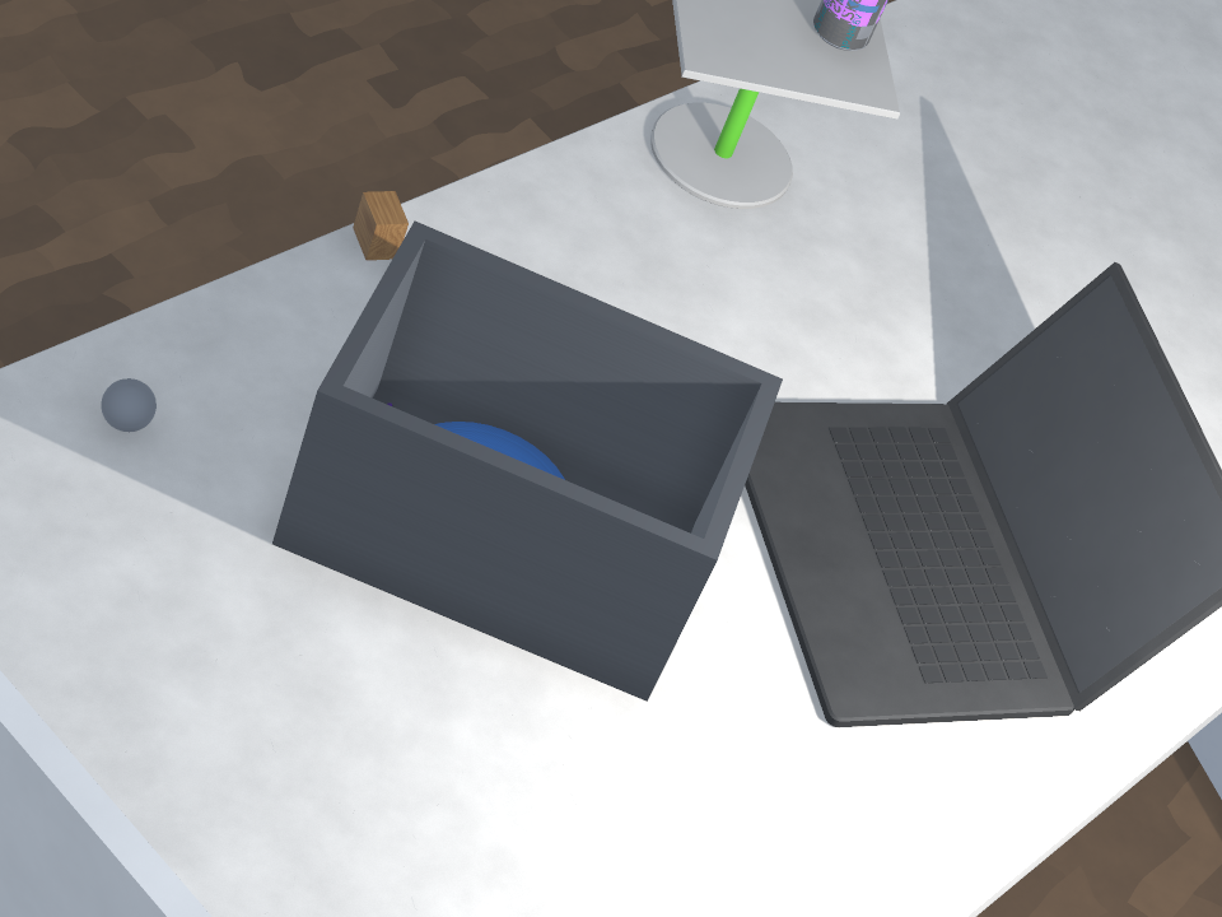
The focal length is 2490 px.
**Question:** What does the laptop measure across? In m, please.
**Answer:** 0.36

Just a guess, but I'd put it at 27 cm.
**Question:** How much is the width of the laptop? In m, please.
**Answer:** 0.36

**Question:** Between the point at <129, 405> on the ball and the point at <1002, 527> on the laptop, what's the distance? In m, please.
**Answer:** 0.72

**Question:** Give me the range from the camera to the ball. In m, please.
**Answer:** 1.83

